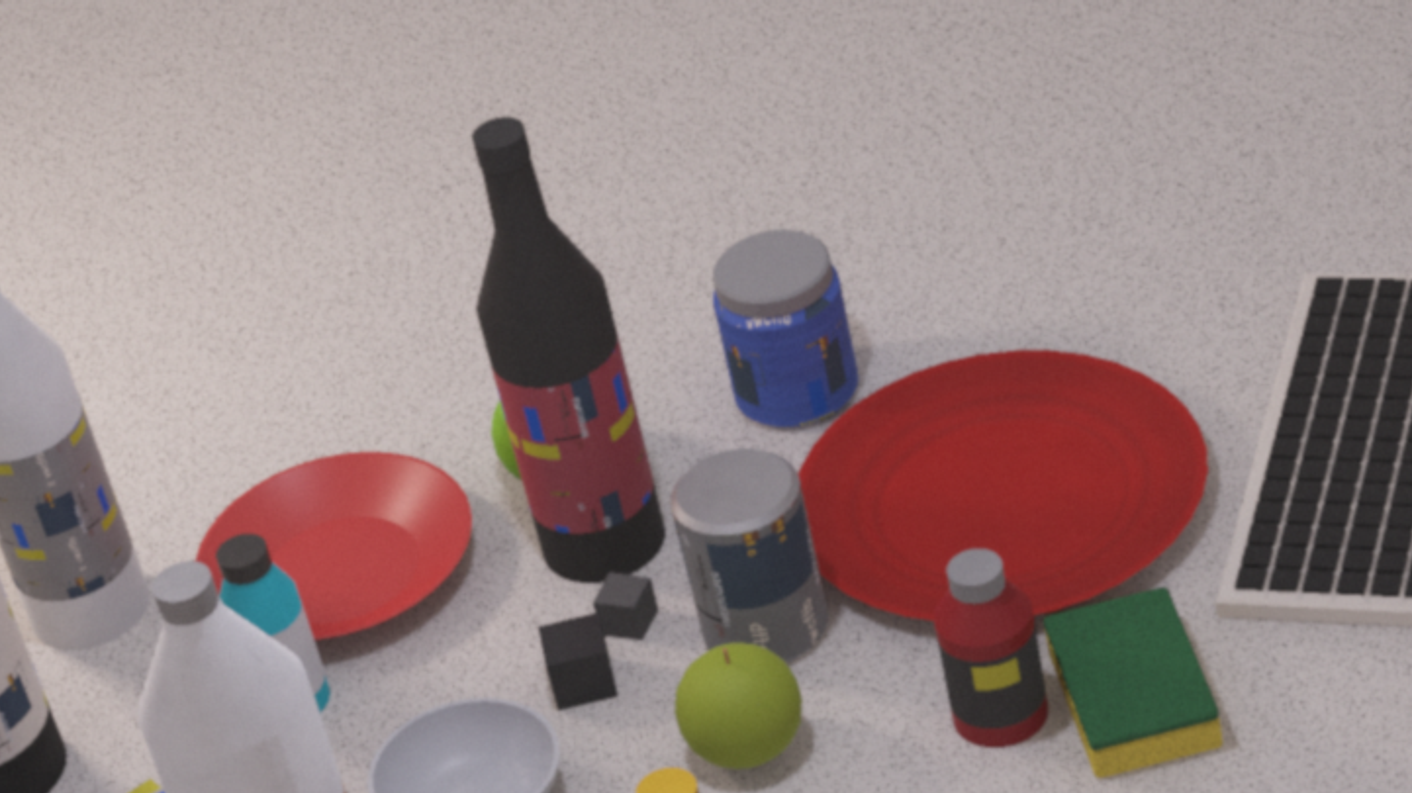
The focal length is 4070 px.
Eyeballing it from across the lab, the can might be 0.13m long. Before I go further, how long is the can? That's around 0.12m.
